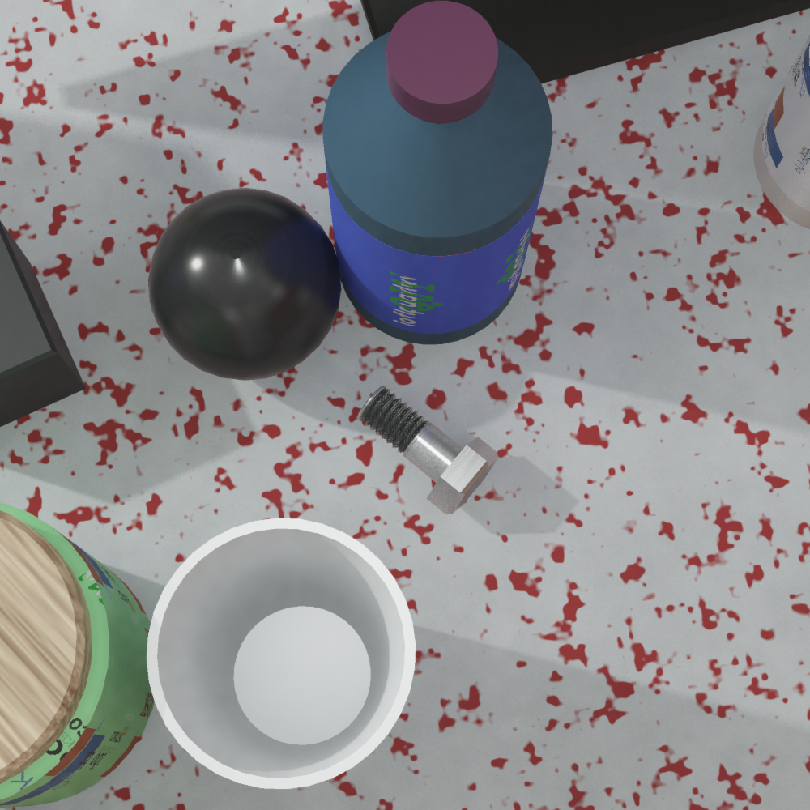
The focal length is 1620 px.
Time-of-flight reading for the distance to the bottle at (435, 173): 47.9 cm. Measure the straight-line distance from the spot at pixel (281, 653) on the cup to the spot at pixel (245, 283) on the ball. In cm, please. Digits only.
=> 13.6
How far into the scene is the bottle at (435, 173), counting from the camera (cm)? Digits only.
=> 47.9
